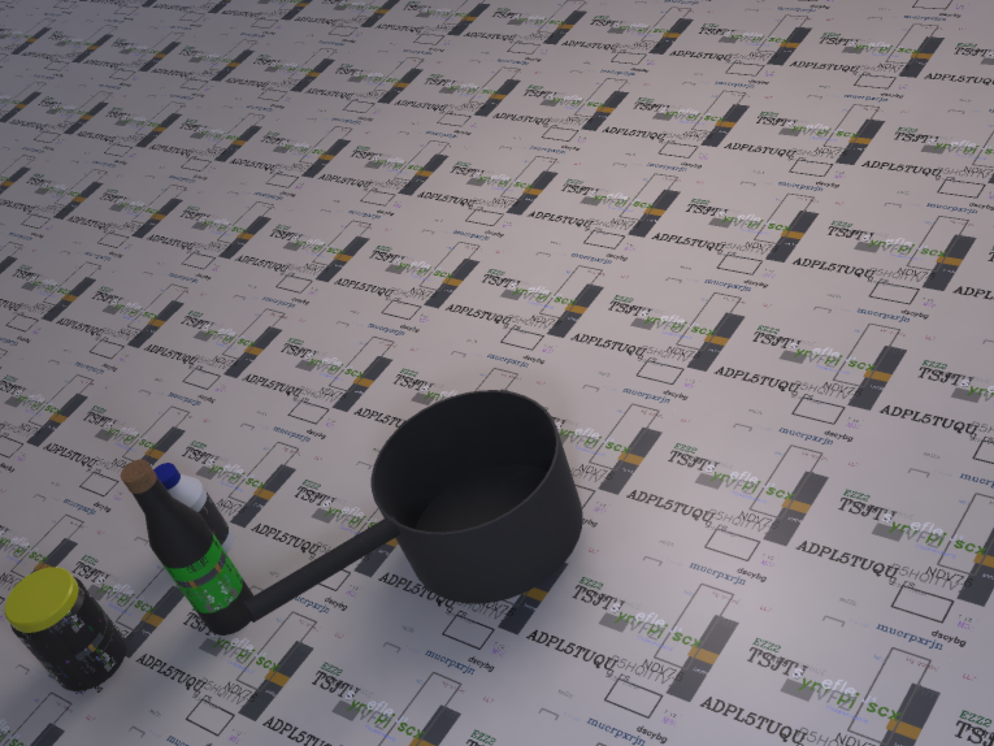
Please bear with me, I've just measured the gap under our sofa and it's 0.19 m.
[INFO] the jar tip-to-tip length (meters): 0.14
